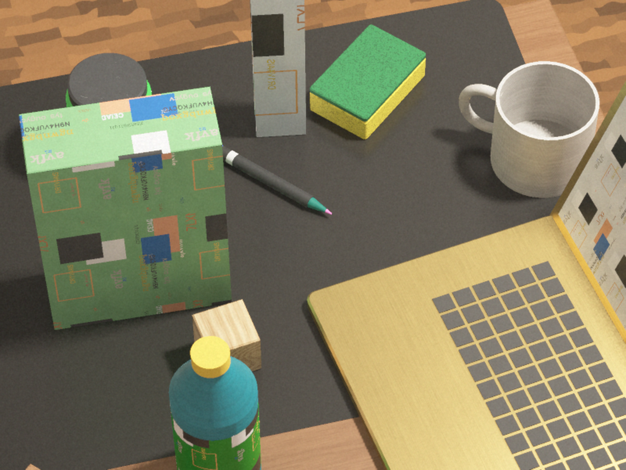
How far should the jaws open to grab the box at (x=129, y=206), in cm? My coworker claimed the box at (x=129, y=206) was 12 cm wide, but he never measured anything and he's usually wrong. 16
